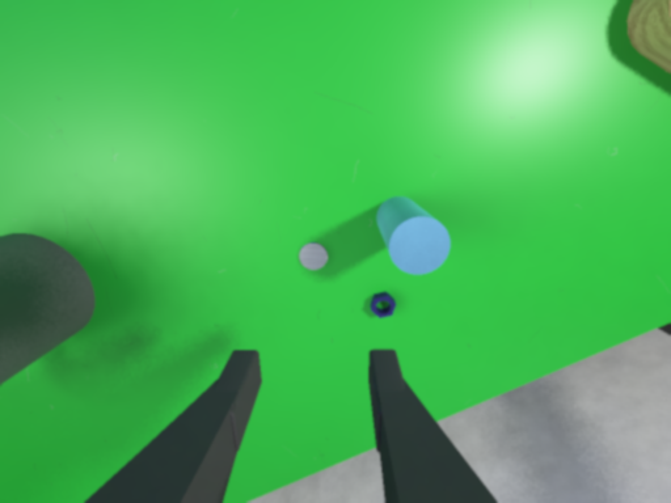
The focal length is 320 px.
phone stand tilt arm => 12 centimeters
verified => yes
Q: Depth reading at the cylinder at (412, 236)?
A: 15 centimeters
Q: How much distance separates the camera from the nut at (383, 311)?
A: 23.3 centimeters
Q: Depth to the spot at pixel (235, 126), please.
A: 20.1 centimeters
